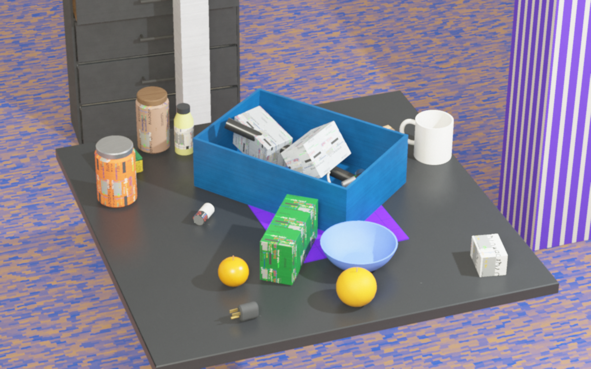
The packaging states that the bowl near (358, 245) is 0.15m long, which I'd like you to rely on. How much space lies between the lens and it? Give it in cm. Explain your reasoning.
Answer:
Physical size: about 15.0 cm (from the question)
Opposite edges: (320, 244), (397, 247)
Apparent size = sqrt((397 - 320)^2 + (247 - 244)^2) = 77 px
Focal length: about 1740 px
Distance = focal length * physical size / apparent size = 1740 * 15.0 / 77 = 339.0 cm
